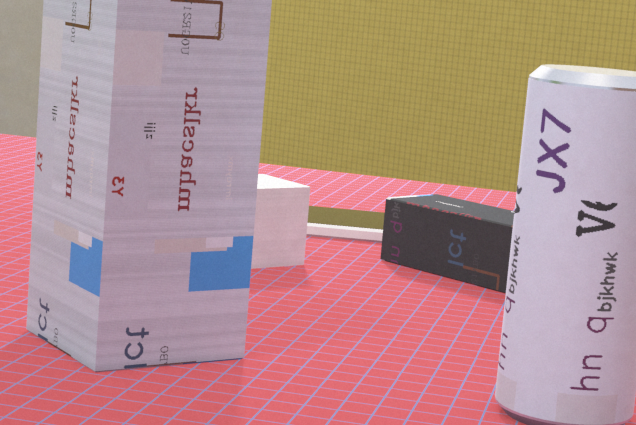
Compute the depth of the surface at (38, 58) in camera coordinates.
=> 4511 millimetres
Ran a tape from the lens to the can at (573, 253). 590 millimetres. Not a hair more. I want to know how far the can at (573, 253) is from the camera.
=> 590 millimetres
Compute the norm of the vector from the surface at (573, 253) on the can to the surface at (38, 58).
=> 4435 millimetres
